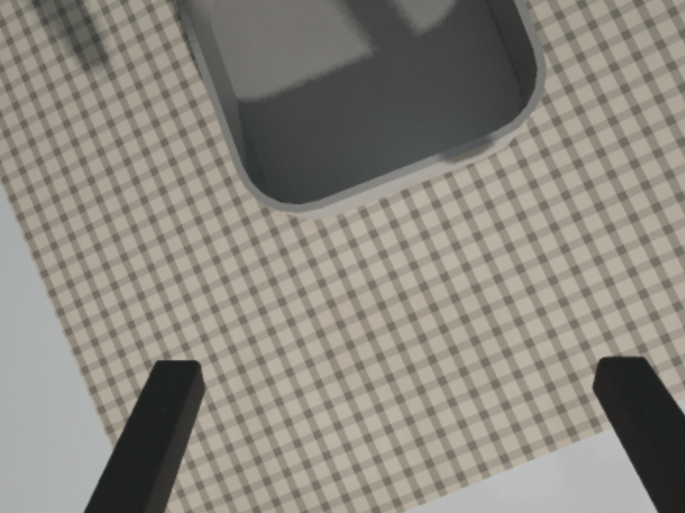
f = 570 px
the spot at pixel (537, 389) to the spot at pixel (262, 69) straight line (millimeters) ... 170
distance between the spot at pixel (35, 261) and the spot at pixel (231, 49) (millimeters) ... 128
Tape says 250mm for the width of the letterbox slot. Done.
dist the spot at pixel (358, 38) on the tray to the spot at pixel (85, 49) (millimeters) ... 121
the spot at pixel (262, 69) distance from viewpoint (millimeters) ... 238
